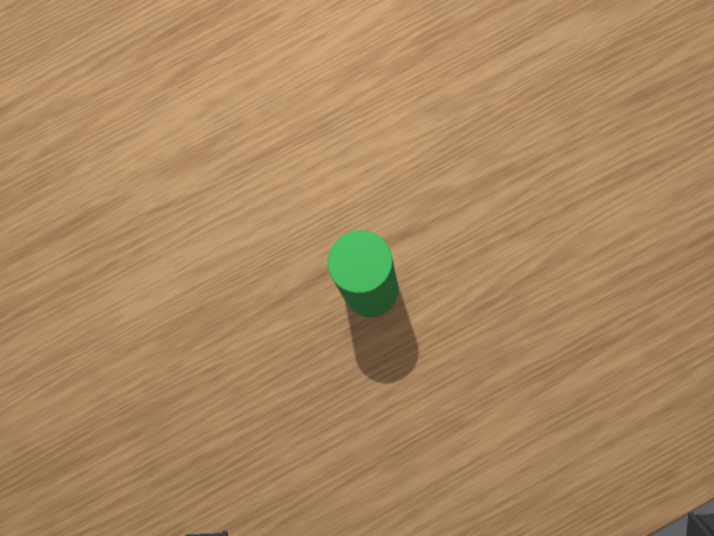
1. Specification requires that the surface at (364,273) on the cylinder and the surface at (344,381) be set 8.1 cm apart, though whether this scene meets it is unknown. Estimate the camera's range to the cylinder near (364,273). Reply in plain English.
Maybe 39.6 cm.
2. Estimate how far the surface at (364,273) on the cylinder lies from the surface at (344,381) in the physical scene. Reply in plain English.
Around 9.5 cm, point to point.
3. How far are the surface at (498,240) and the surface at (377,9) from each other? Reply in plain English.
About 20.9 cm, straight-line.
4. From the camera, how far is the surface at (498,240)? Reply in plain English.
The camera is 46.9 cm from the surface at (498,240).
